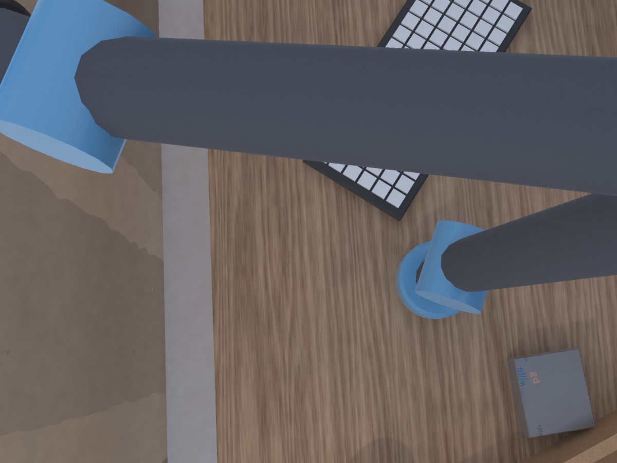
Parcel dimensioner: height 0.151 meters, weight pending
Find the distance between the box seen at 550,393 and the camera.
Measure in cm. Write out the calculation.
Actual size ≈ 7.5 cm
Edges: (514, 400), (586, 385)
Apparent size = √((586 - 514)² + (400 - 385)²) = 74 px
Focal length ≈ 710 px
Depth = focal length · actual size / apparent size = 710 · 7.5 / 74 = 72.0 cm
